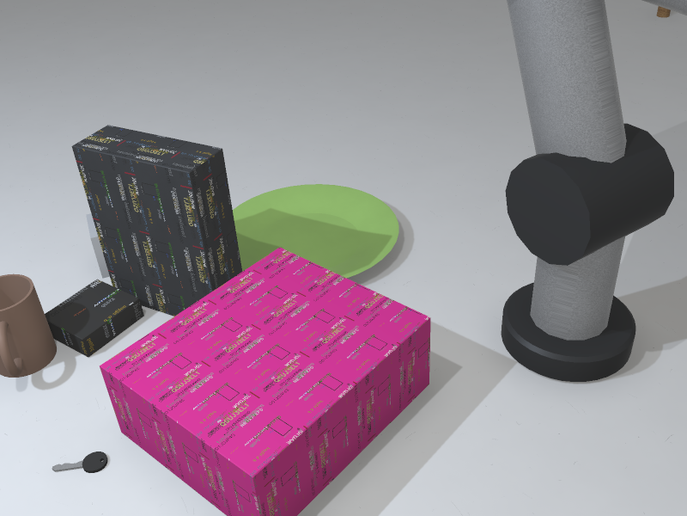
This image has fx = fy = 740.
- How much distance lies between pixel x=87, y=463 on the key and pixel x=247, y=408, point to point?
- 19.1 centimetres.
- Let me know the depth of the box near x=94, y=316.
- 84.6 centimetres.
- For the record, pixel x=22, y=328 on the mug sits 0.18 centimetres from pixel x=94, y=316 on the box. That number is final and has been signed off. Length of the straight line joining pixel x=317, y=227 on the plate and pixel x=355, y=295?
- 28.7 centimetres.
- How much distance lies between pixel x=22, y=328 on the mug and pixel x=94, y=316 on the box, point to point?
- About 8.3 centimetres, going by the photo. Is 0.18 centimetres a typo?
